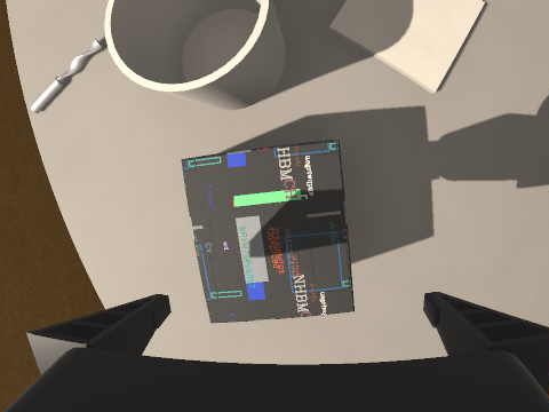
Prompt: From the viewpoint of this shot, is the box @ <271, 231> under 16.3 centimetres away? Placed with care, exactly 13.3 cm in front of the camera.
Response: Yes.

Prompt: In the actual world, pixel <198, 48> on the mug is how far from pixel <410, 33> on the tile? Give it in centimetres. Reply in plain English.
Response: Straight-line distance, pixel <198, 48> on the mug to pixel <410, 33> on the tile: 10.5 centimetres.

